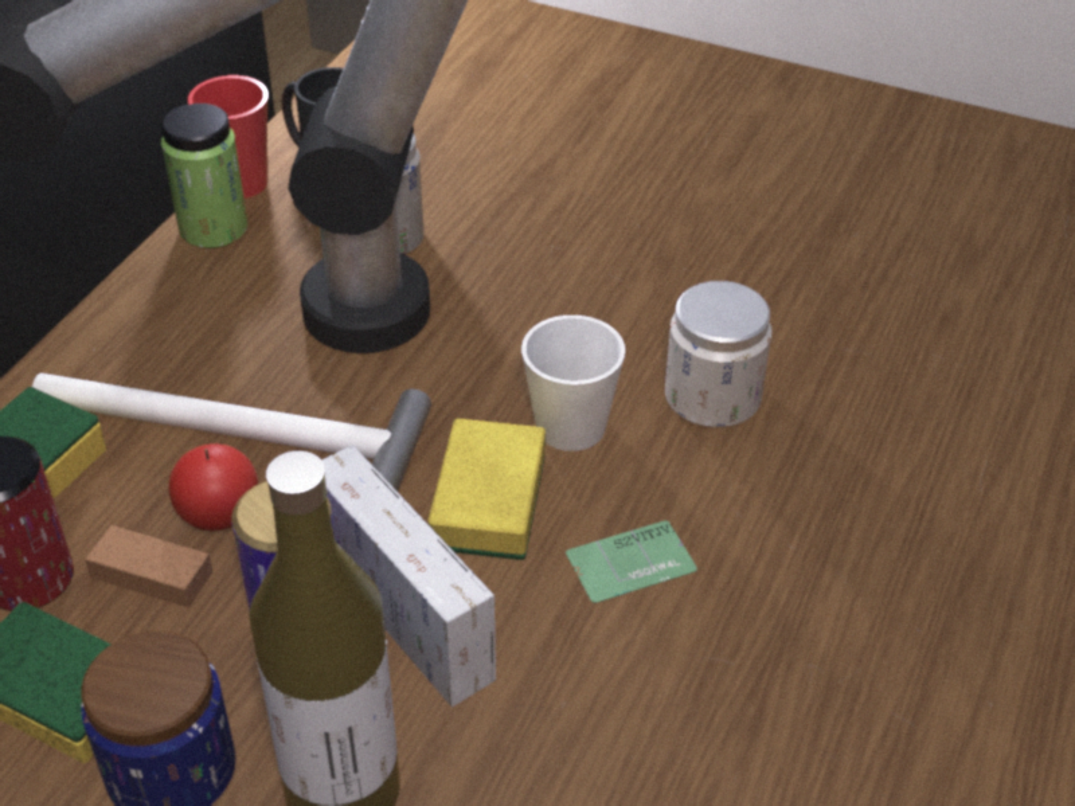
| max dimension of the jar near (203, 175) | 13.1 centimetres |
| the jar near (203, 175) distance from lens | 135.3 centimetres |
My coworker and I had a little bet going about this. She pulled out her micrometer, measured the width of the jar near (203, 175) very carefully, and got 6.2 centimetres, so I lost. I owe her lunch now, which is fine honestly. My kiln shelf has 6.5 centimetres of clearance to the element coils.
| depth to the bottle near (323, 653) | 85.2 centimetres |
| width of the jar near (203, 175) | 6.2 centimetres |
